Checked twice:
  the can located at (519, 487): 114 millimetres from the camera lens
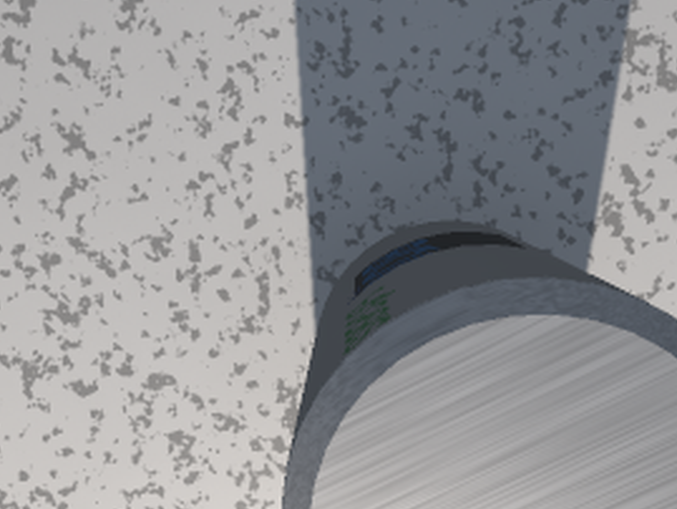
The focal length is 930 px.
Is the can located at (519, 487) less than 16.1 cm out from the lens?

yes

